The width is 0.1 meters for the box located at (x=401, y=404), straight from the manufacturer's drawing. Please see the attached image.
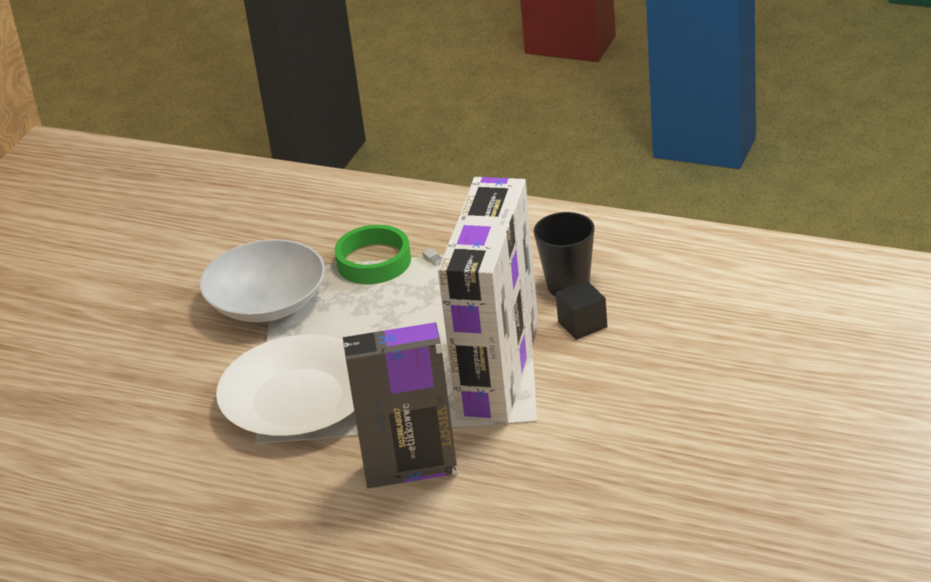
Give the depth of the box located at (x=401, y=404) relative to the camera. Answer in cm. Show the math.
Physical size = 10.0 cm (your figure)
Edge pixels: (354, 412), (447, 397)
Size in pixels = √((447 − 354)² + (412 − 397)²) = 94 px
Focal length ≈ 1970 px
Depth = focal length × physical size / size in pixels = 1970 × 10.0 / 94 = 209.6 cm
